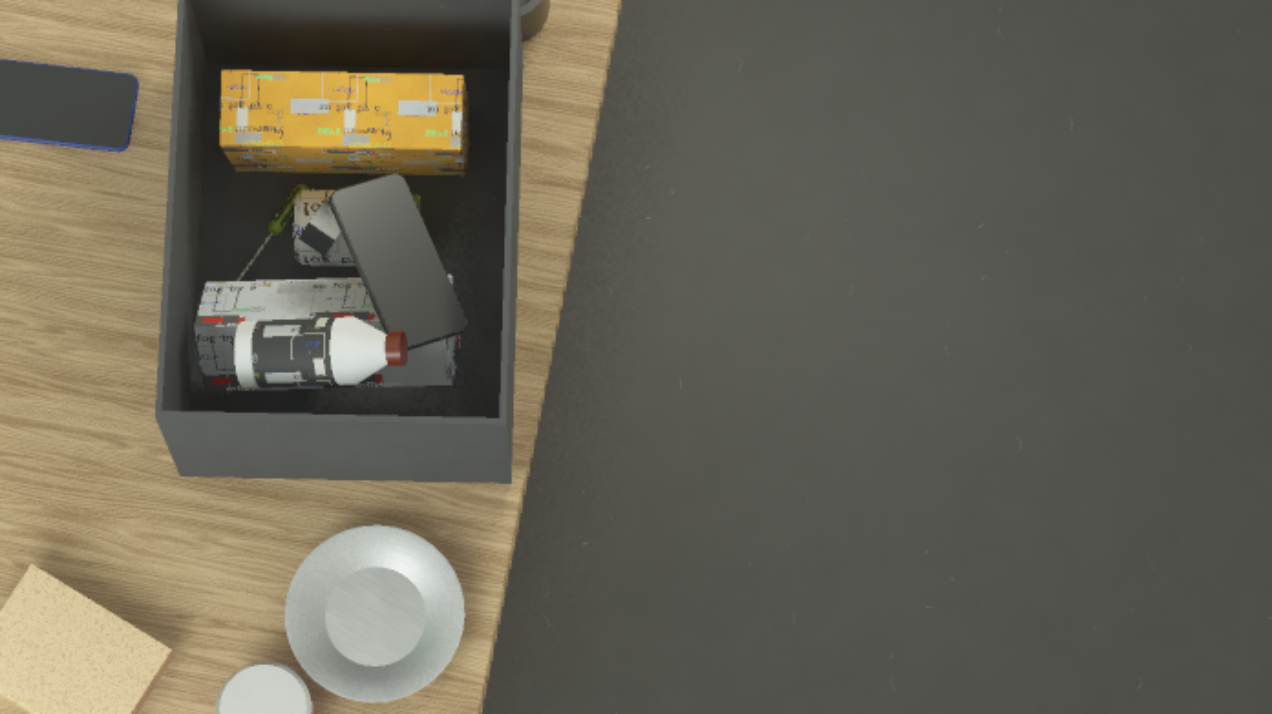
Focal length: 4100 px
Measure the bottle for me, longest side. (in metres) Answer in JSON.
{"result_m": 0.15}
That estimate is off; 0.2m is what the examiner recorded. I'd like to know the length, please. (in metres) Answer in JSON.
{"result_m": 0.2}
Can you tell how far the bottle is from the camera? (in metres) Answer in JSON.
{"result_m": 4.73}
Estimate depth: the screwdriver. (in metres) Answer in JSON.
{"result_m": 5.05}
